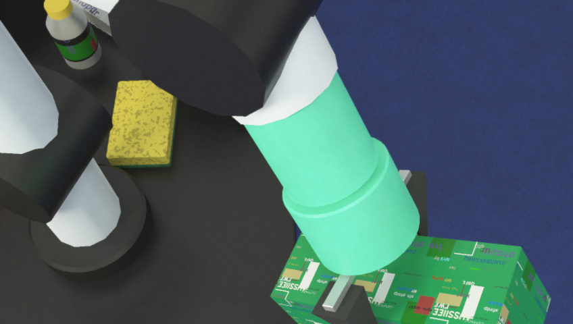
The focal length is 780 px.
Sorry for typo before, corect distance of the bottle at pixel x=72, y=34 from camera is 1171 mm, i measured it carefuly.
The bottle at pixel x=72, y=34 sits 1171 mm from the camera.
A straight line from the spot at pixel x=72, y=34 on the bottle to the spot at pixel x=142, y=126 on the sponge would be 184 mm long.
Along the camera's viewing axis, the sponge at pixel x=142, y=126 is 1135 mm out.
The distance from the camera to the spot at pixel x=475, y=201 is 2025 mm.
